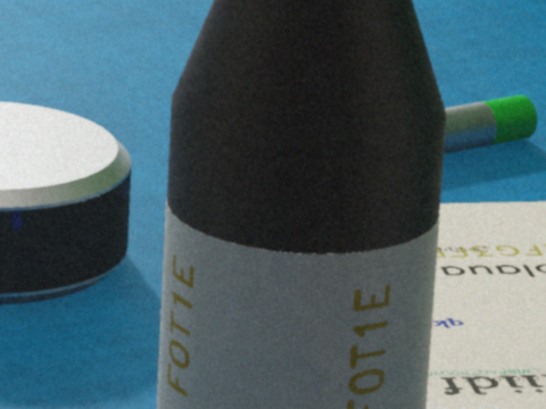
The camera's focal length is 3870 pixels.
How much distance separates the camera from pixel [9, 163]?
About 1104 mm.
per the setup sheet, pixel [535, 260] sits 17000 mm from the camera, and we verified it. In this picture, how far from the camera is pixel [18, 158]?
About 1108 mm.
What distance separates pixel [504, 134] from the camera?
About 1243 mm.
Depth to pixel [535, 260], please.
That 17000 mm doesn't fit this picture. I'd estimate 1091 mm.
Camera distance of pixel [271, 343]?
About 830 mm.
